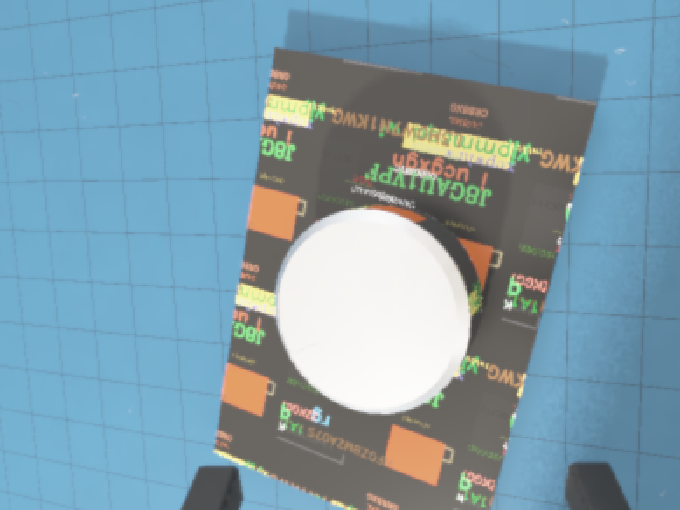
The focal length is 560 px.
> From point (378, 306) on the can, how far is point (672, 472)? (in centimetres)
Approx. 14.4 centimetres.
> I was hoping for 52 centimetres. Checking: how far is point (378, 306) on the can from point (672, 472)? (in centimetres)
Approx. 14.4 centimetres.
